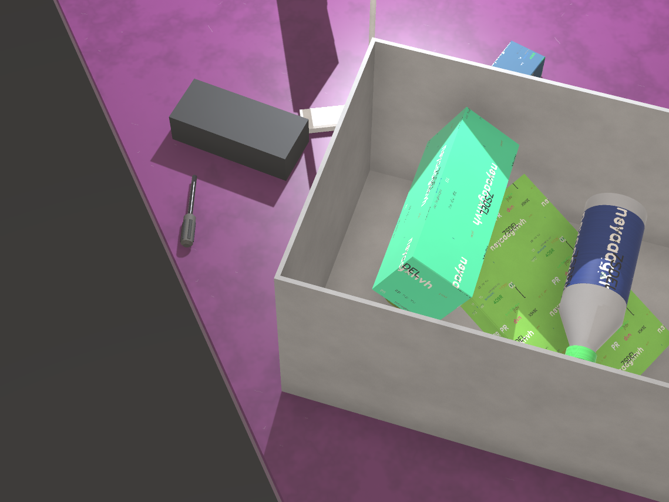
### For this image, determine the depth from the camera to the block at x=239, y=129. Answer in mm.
approximately 1489 millimetres

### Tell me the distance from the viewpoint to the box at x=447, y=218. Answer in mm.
approximately 1235 millimetres

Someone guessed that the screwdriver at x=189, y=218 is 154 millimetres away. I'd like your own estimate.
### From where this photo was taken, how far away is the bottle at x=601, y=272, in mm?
approximately 1285 millimetres

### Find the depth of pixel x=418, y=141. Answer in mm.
approximately 1435 millimetres

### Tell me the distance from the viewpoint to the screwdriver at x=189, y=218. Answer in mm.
approximately 1455 millimetres

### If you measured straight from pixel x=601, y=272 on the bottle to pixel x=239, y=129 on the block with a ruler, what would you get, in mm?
approximately 449 millimetres

